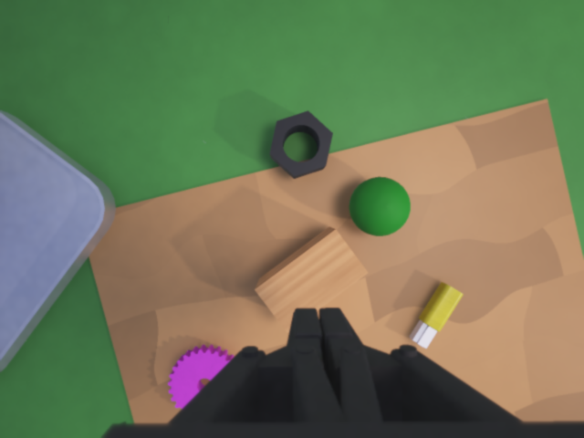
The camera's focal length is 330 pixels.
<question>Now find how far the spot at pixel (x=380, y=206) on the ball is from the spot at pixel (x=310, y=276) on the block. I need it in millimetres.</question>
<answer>61 mm</answer>
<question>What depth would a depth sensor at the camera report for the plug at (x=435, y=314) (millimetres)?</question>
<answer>230 mm</answer>
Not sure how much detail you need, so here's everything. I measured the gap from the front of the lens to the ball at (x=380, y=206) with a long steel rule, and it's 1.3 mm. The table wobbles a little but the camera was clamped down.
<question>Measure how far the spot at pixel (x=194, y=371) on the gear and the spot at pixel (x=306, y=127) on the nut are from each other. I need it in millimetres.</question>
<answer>188 mm</answer>
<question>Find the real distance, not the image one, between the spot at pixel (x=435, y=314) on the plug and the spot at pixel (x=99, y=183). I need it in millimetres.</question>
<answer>254 mm</answer>
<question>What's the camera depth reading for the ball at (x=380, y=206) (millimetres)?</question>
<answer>About 200 mm, going by the photo. Is 1.3 mm a typo?</answer>
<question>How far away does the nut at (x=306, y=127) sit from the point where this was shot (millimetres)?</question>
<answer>221 mm</answer>
